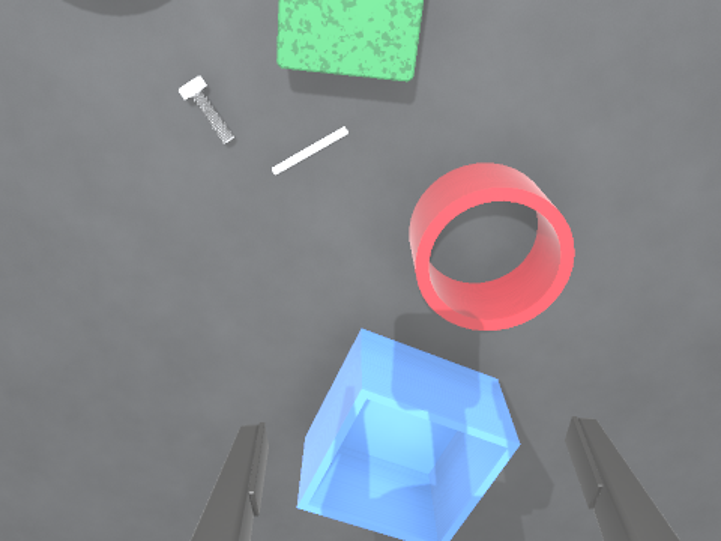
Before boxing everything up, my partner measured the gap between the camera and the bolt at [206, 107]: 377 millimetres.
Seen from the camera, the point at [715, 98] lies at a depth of 386 millimetres.
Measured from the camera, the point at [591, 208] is 420 millimetres away.
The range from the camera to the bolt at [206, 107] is 377 millimetres.
